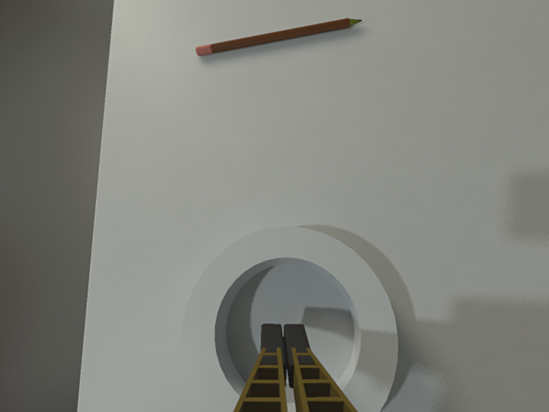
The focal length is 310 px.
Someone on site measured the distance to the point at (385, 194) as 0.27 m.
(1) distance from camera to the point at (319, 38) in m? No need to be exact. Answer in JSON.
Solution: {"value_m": 0.34}
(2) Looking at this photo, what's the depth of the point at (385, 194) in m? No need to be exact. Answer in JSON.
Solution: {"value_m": 0.27}
